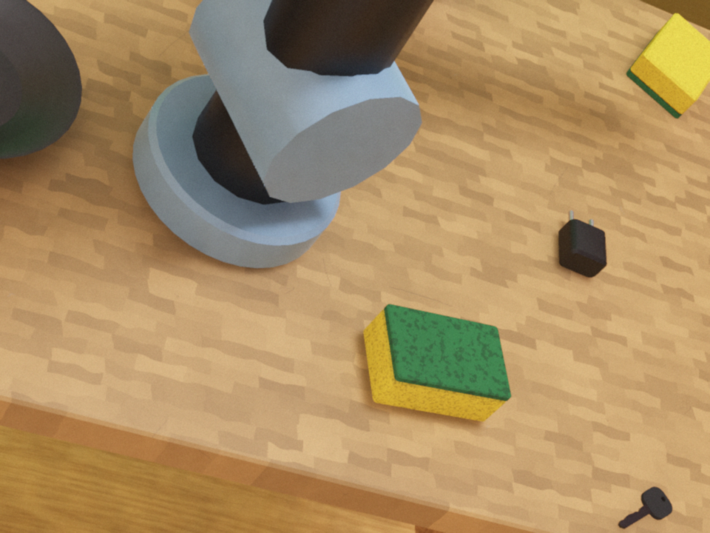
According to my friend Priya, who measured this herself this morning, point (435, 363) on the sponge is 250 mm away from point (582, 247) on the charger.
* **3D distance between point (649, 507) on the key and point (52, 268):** 515 mm
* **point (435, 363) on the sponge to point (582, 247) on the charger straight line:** 250 mm
